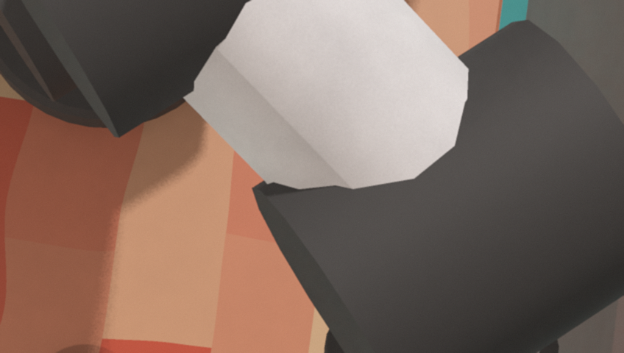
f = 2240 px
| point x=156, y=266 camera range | 1221mm |
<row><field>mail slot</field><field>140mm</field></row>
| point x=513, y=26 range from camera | 834mm |
